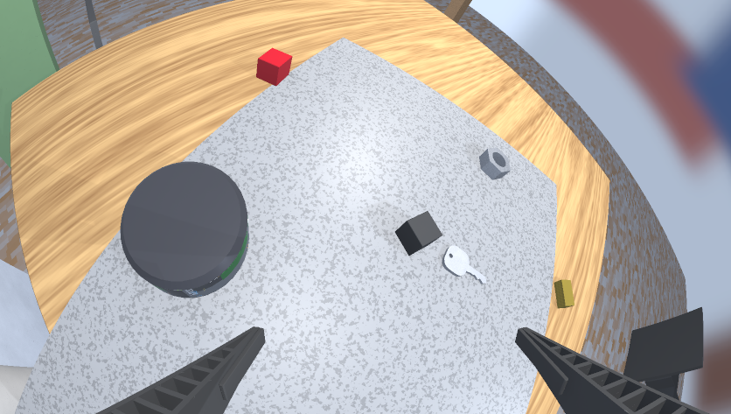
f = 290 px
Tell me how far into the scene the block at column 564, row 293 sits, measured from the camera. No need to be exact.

Approximately 26 cm.

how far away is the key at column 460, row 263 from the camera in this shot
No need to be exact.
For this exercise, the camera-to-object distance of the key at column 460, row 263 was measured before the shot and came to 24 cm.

Depth: 24 cm.

